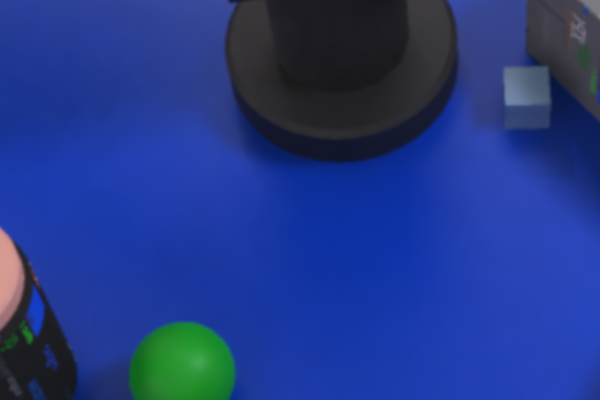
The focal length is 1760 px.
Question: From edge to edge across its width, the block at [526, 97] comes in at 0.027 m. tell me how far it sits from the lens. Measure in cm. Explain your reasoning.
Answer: True size = 2.7 cm (as stated)
Opposite edges: (503, 97), (549, 97)
Size in the image = 549 − 503 = 46 px
Distance from the camera = focal length × true size / size in the image = 1760 × 2.7 / 46 = 103.3 cm
